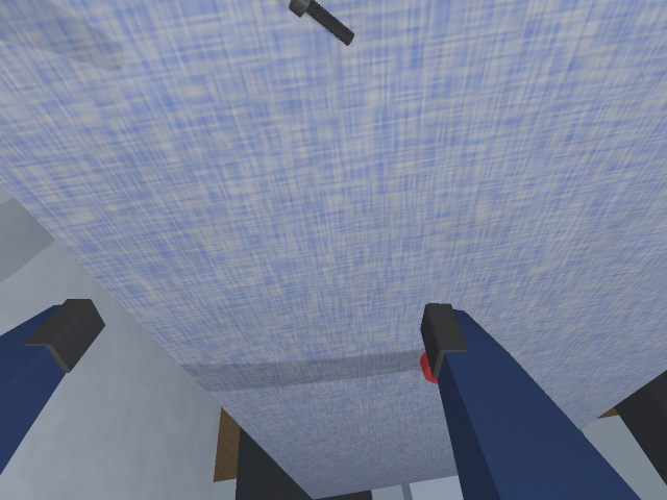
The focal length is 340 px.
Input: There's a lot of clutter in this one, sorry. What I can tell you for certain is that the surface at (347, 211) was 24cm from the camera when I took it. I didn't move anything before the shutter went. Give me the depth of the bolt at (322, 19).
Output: 15cm
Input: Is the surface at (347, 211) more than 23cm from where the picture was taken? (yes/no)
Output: yes
